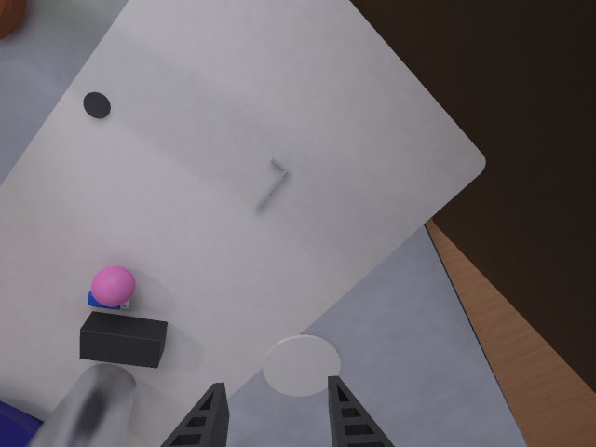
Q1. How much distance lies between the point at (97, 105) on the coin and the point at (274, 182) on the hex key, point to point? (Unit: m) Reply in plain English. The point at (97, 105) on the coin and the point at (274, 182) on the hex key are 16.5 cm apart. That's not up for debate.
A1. 0.165 m

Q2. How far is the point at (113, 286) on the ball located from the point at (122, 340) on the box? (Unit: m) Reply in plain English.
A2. 0.068 m

